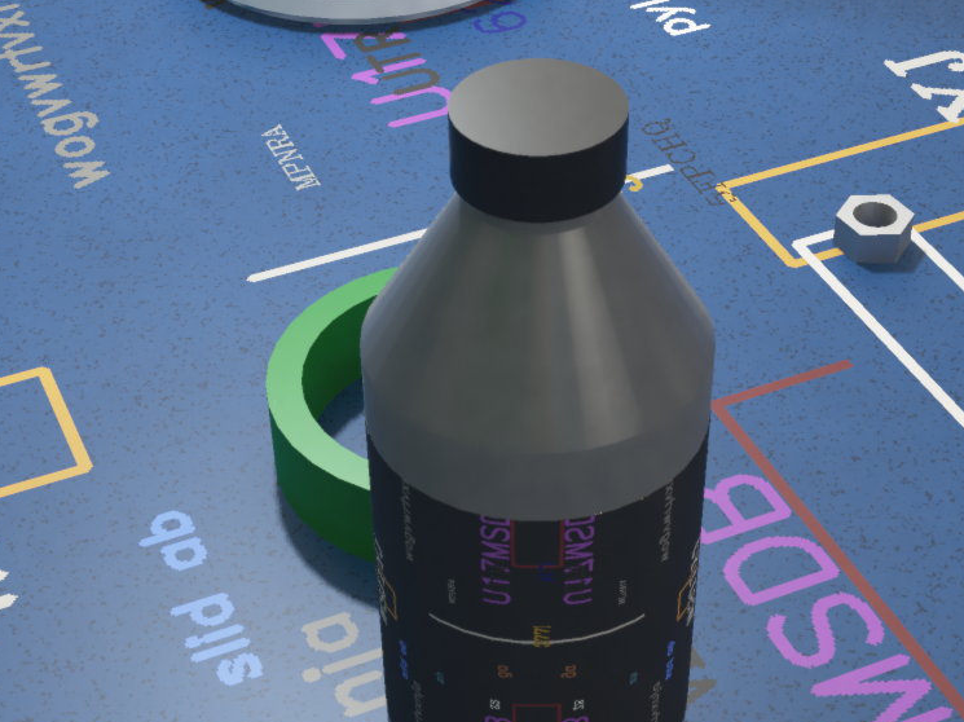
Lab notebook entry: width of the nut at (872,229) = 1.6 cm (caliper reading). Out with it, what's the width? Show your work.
Real size = 1.6 cm (from the question)
There's nothing to calculate: the width is 1.6 cm.
